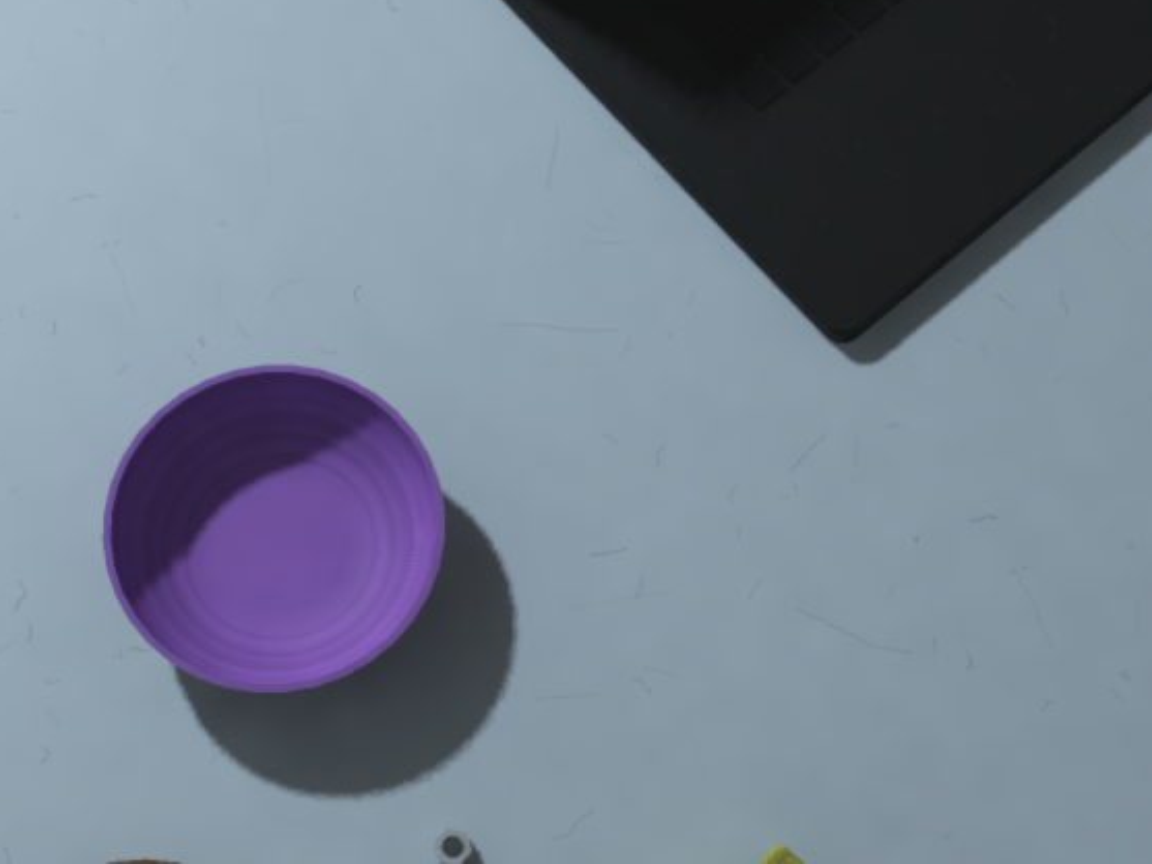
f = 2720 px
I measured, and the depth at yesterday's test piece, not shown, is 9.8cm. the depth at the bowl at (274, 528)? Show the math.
True span ~ 13.0 cm
Edge pixels: (104, 529), (443, 529)
Span in pixels = 443 - 104 = 339 px
Depth = focal length * true span / span in pixels = 2720 * 13.0 / 339 = 104.3 cm
